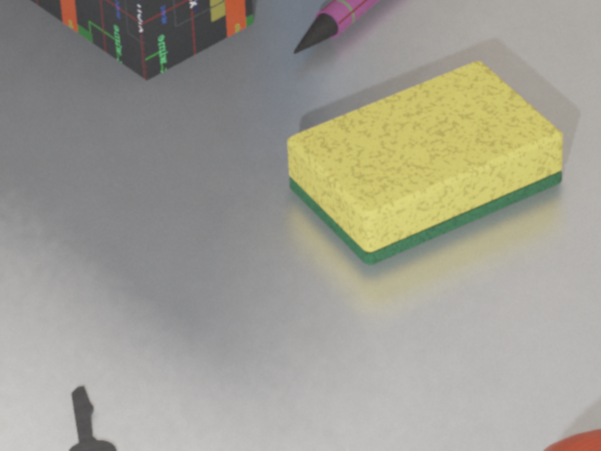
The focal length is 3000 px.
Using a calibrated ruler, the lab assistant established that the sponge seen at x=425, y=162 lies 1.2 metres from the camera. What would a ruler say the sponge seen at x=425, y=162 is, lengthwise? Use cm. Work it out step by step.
Distance = 120.0 cm, as given
Endpoints: (311, 209), (538, 111)
Apparent size = sqrt((538 - 311)^2 + (209 - 111)^2) = 247 px
Real size = distance * apparent size / focal length = 120.0 * 247 / 3000 = 9.9 cm
